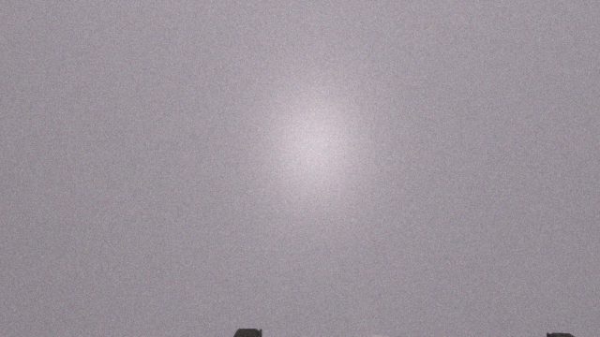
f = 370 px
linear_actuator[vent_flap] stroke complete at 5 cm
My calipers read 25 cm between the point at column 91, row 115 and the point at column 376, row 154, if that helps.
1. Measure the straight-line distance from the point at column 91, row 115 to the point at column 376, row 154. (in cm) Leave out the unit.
25
